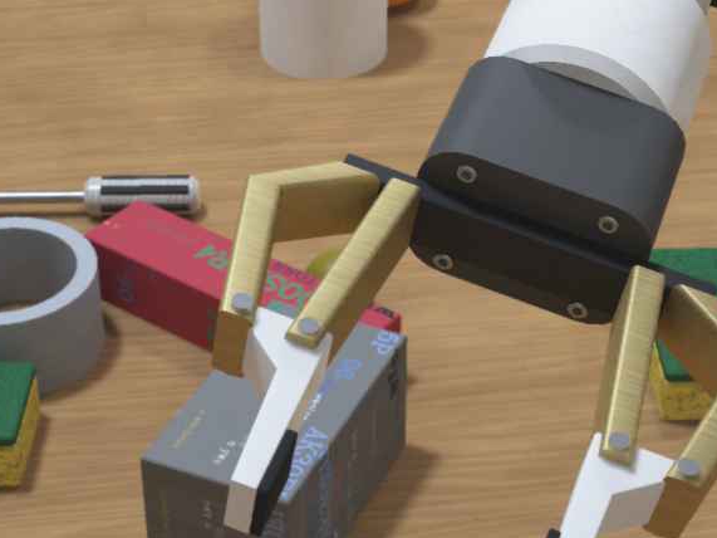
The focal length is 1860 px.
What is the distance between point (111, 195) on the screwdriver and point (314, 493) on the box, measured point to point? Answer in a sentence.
Going straight from point (111, 195) on the screwdriver to point (314, 493) on the box covers 31.7 cm.
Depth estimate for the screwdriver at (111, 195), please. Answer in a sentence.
Along the camera's viewing axis, the screwdriver at (111, 195) is 106.6 cm out.
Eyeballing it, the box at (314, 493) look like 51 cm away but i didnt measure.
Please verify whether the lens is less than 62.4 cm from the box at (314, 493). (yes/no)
no
